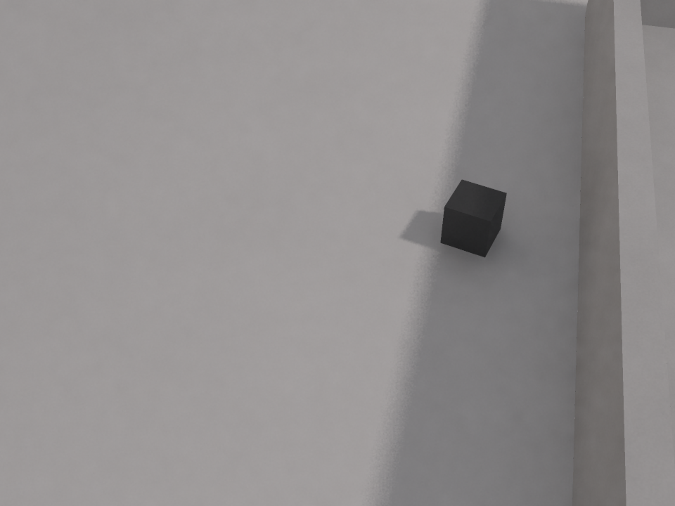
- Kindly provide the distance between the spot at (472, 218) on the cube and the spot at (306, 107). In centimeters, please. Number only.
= 13.7
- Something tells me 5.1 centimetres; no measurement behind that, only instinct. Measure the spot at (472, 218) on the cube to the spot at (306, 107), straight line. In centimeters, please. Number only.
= 13.7
